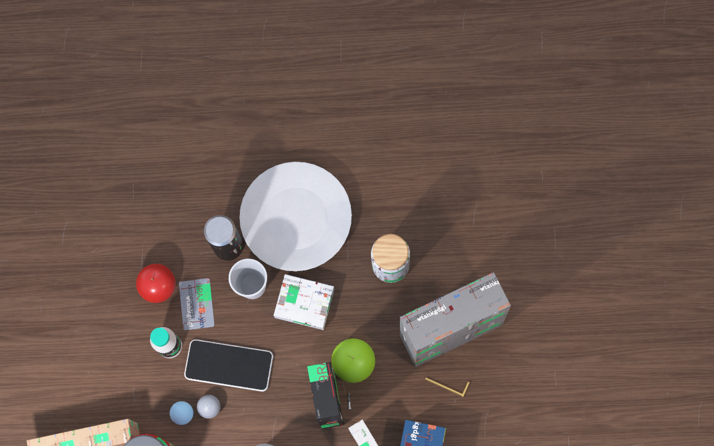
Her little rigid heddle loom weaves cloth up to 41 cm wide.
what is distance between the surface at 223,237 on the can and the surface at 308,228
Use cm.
about 19 cm

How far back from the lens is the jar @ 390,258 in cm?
about 246 cm

